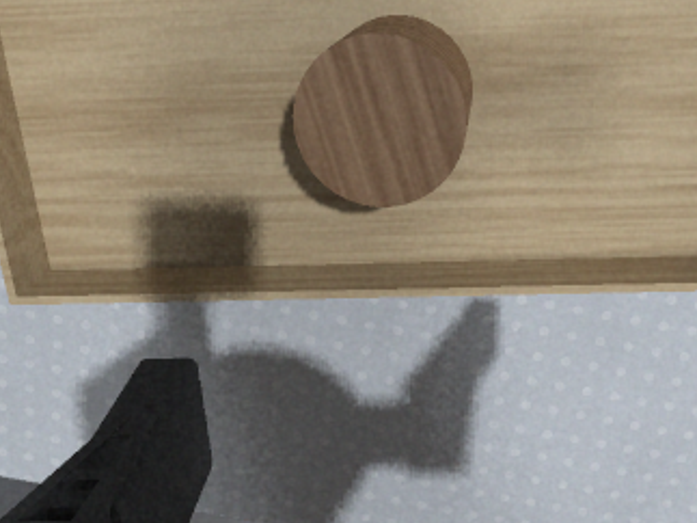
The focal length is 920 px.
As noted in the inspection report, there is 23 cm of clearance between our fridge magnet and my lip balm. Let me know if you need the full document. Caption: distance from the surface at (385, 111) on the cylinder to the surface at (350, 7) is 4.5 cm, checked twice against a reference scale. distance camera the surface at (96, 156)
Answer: Around 24.9 cm
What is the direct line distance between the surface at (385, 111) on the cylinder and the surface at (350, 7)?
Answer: 4.5 cm
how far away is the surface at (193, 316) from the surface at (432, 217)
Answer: Around 7.4 cm
